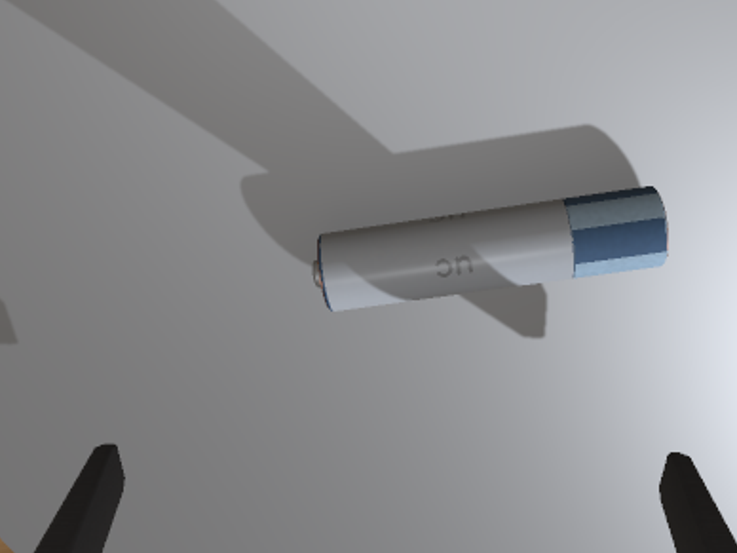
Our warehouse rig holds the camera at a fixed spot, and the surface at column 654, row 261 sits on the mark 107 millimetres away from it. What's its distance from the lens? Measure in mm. 107 millimetres.
